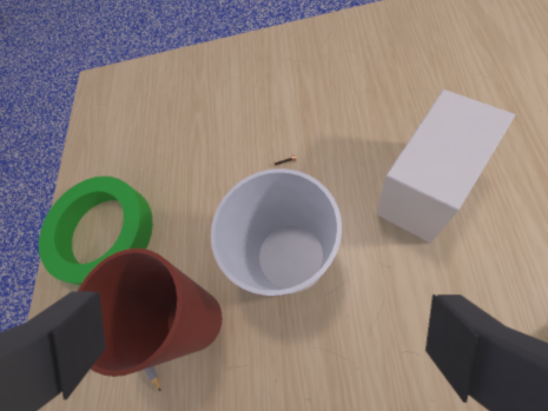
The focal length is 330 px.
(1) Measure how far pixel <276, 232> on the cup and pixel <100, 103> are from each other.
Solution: around 29.7 centimetres
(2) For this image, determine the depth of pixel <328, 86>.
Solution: around 36.2 centimetres
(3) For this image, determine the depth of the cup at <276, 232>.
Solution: around 30.4 centimetres
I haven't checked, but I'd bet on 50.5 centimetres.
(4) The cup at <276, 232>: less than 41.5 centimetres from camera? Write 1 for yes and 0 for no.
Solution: 1
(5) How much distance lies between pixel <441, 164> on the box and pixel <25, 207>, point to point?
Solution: around 145.5 centimetres
